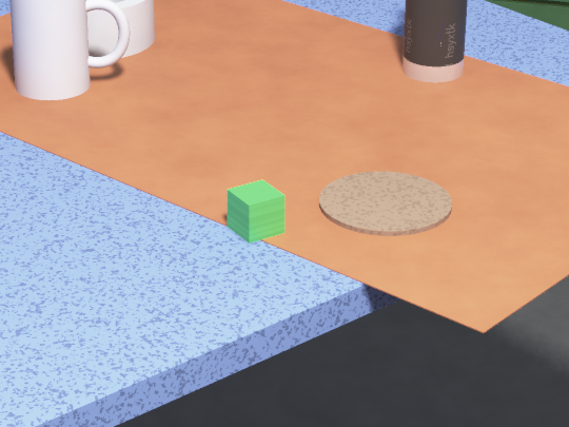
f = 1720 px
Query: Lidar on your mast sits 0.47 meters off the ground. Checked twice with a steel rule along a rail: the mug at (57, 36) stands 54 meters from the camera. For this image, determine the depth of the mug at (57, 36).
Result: It looks closer to 1.45 meters, so I'd double-check that 54 meters.
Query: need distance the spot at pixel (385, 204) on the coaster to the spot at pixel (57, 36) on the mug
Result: Around 0.34 meters, point to point.
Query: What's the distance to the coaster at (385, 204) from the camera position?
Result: It's about 1.3 meters away.
